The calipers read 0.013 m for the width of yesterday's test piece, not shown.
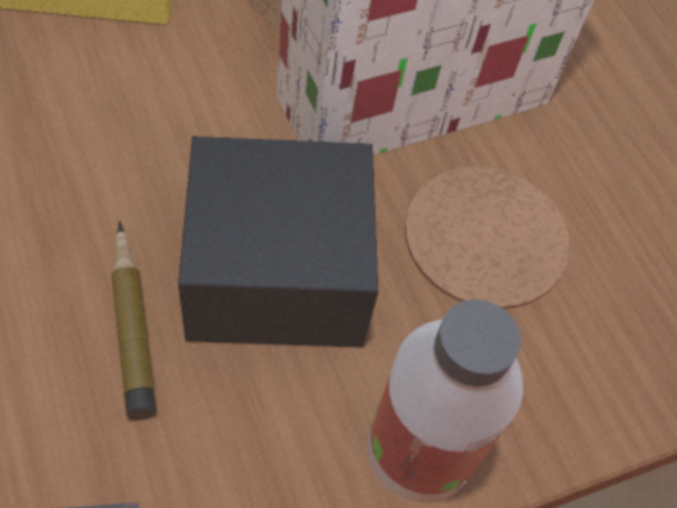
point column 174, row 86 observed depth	0.55 m
